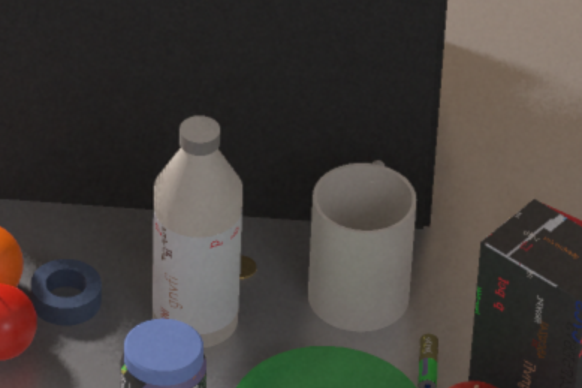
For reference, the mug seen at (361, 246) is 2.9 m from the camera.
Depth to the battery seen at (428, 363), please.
Around 2.92 m
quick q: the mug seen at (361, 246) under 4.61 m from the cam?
Yes
